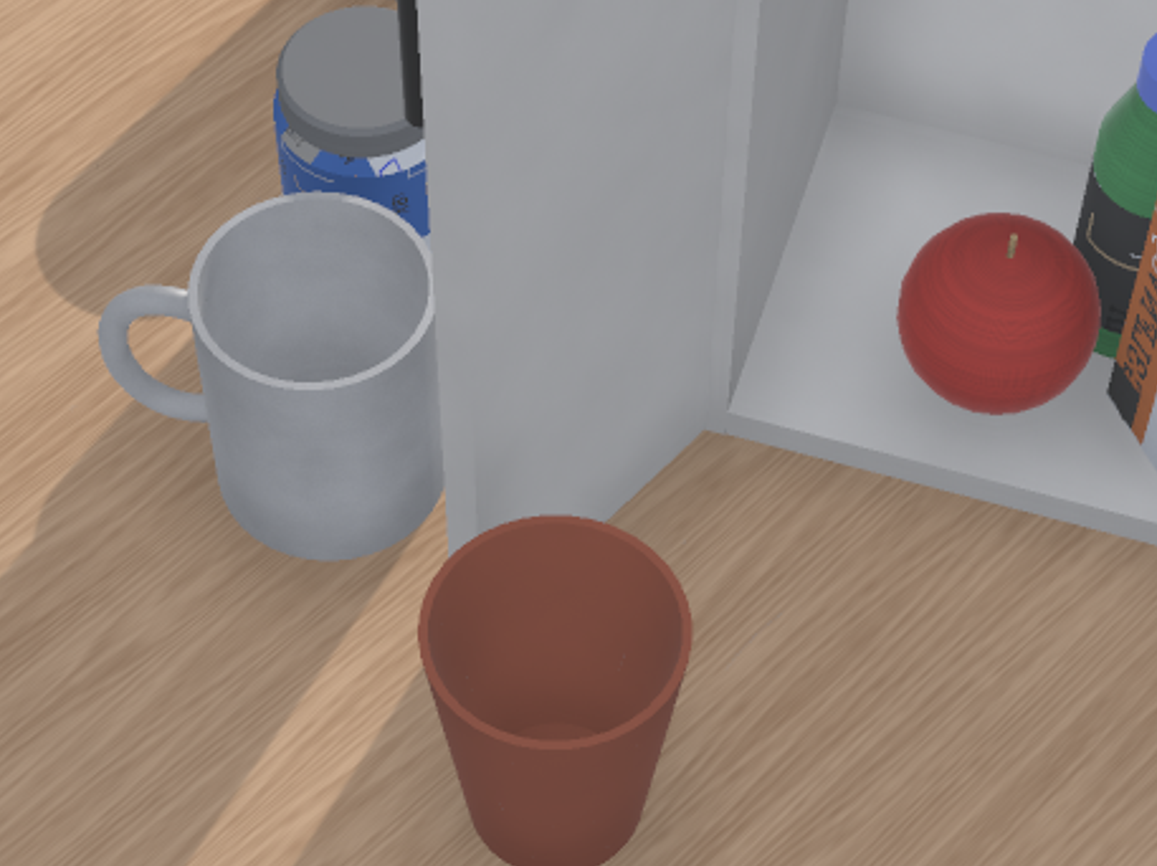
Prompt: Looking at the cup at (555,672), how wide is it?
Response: 7.8 cm

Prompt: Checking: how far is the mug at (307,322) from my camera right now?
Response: 107.4 cm

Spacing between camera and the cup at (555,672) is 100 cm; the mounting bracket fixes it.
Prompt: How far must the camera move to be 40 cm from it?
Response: 60 cm

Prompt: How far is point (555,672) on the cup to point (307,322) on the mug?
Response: 16.6 cm

